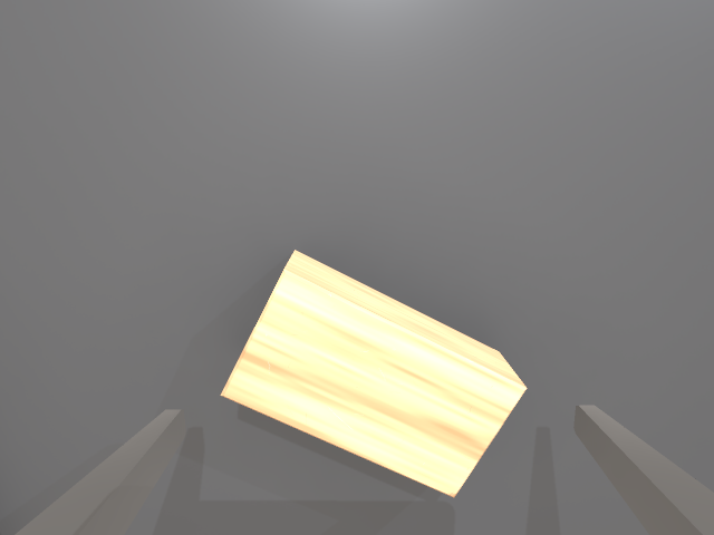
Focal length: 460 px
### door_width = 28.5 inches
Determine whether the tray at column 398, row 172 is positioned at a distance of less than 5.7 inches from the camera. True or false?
True.

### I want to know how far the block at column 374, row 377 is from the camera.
The z-distance from the camera to the block at column 374, row 377 is 4.4 inches.

